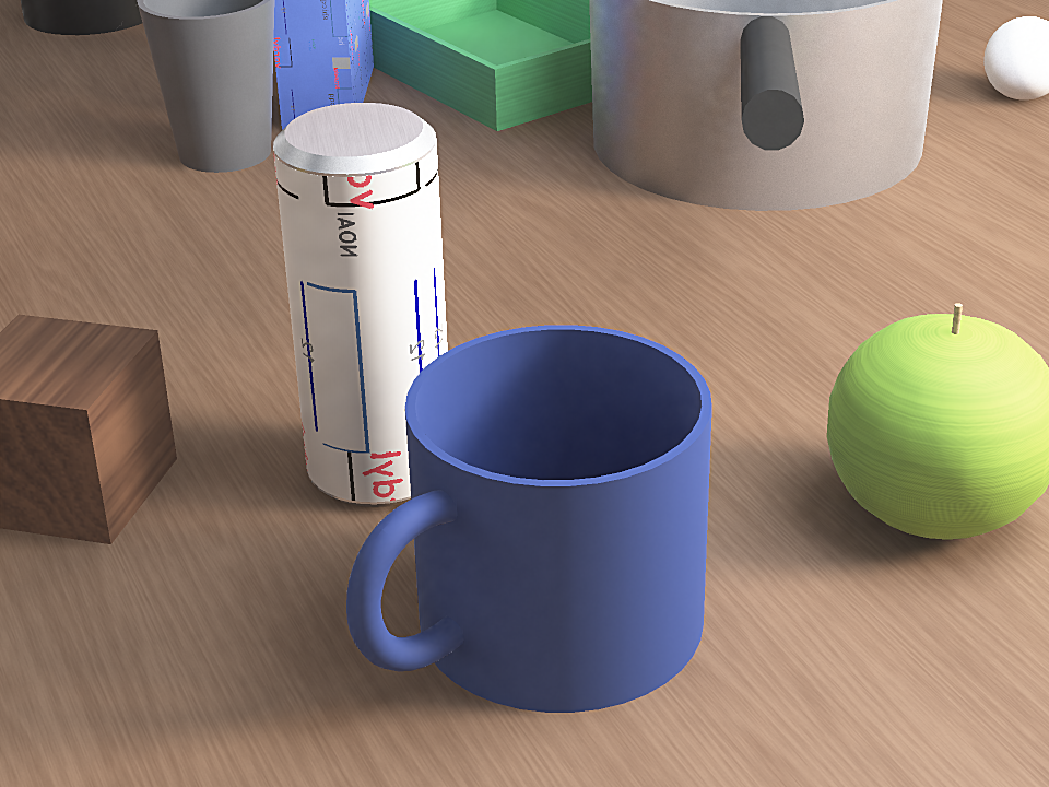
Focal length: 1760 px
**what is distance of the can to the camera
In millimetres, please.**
572 millimetres

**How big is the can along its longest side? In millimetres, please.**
140 millimetres

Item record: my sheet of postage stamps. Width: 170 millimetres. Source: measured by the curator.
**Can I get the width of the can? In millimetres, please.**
52 millimetres

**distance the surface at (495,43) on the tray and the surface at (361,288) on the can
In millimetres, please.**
469 millimetres

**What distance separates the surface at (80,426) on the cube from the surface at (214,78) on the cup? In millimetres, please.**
303 millimetres

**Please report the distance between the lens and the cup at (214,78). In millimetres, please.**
839 millimetres

